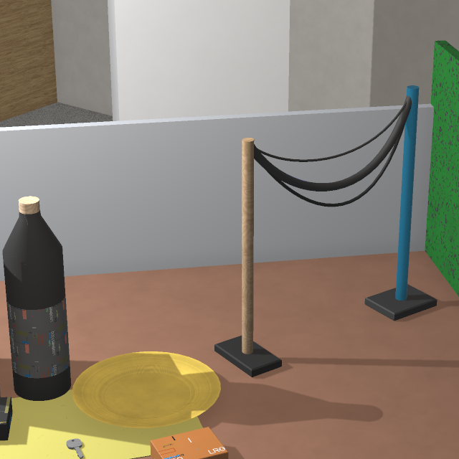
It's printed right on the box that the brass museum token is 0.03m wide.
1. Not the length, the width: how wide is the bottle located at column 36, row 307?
0.09m
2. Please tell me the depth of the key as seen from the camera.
1.76m
